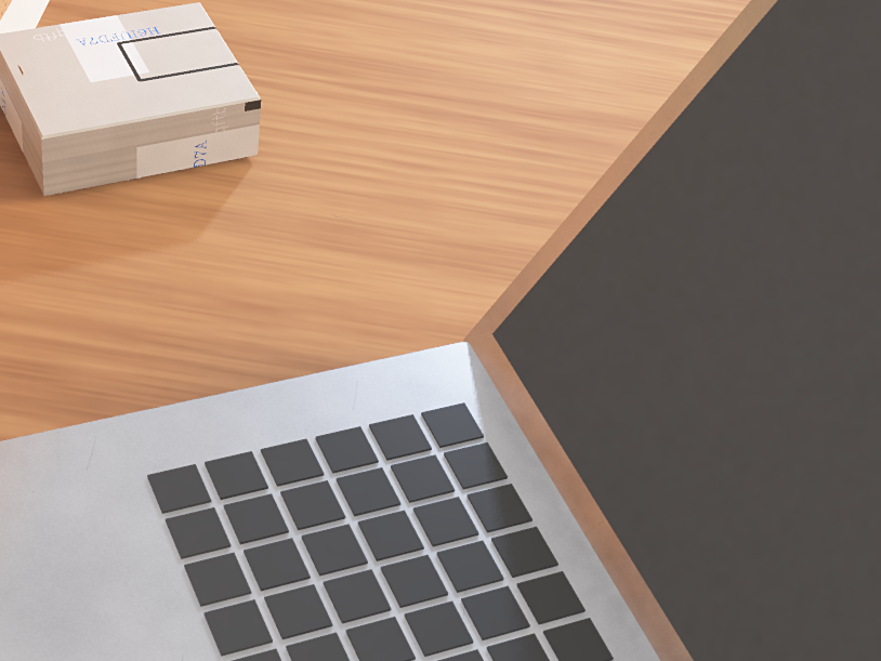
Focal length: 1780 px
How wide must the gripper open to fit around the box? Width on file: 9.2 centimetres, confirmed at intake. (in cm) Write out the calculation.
Physical size = 9.2 cm, as given
Answer: 9.2 cm
